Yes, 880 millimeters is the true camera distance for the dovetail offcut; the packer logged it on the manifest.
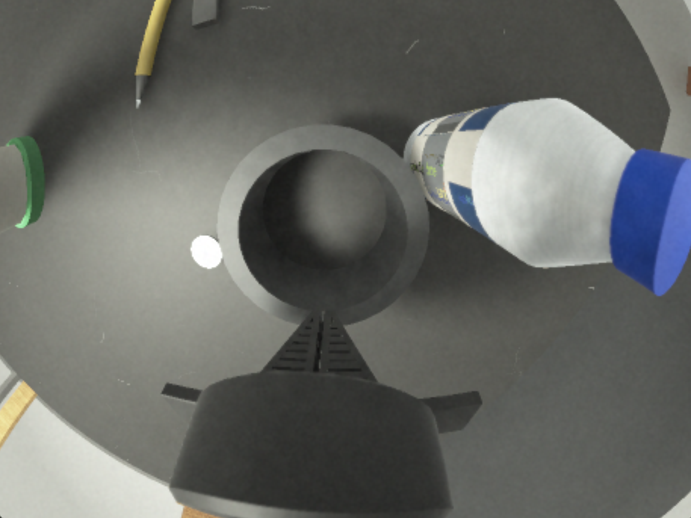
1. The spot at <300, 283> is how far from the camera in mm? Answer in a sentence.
The camera sees the spot at <300, 283> at a depth of 152 millimeters.
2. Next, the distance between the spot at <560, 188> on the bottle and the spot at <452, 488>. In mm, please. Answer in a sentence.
The distance from the spot at <560, 188> on the bottle to the spot at <452, 488> is 640 millimeters.
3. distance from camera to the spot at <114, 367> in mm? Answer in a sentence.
The camera sees the spot at <114, 367> at a depth of 211 millimeters.
